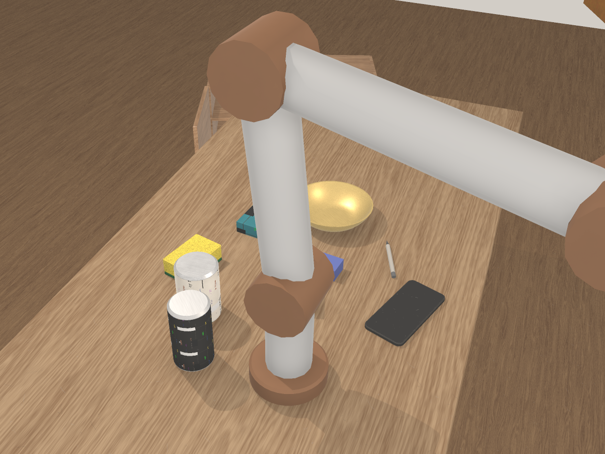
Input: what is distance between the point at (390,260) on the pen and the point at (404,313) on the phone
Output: 145mm
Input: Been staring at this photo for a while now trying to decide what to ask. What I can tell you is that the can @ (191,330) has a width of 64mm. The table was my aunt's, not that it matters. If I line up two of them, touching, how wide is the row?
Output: 128mm
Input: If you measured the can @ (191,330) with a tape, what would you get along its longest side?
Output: 131mm
